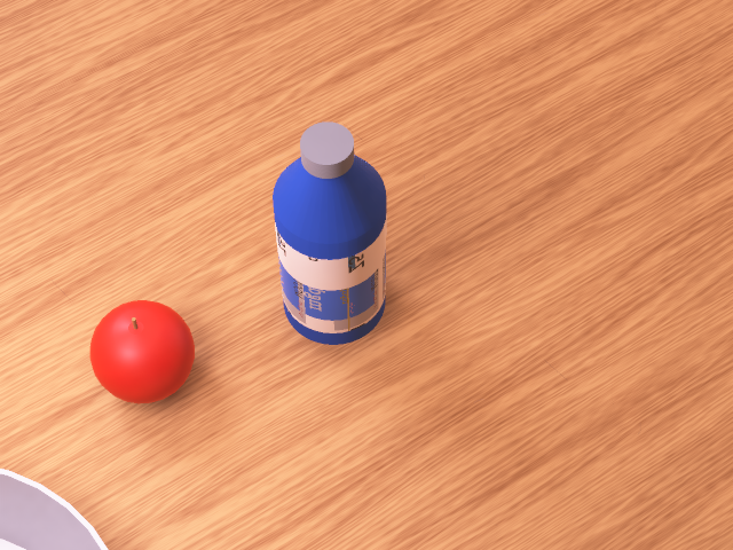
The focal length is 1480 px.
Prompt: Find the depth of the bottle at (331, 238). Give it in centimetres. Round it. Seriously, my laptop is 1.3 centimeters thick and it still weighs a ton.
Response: 85

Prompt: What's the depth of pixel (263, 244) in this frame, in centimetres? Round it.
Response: 99

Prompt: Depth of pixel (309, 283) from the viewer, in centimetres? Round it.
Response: 89

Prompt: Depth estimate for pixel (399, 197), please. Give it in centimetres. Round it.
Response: 101

